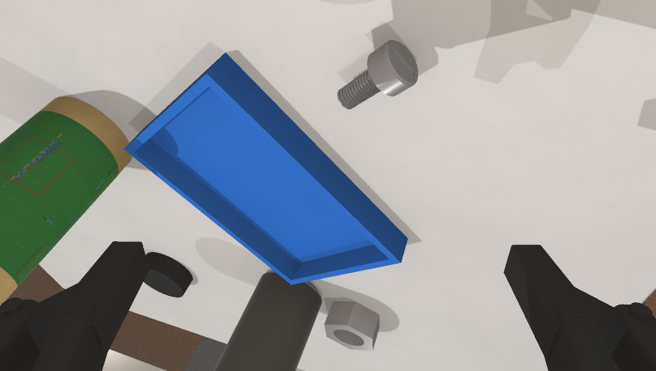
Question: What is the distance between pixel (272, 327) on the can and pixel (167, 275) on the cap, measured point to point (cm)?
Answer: 13.4

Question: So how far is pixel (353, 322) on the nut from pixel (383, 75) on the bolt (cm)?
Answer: 22.1

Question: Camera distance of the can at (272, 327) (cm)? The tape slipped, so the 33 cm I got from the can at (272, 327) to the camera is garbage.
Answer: 30.9

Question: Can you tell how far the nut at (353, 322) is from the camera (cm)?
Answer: 33.1

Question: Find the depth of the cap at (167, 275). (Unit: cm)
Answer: 39.2

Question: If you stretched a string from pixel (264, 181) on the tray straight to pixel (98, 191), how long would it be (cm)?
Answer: 10.5

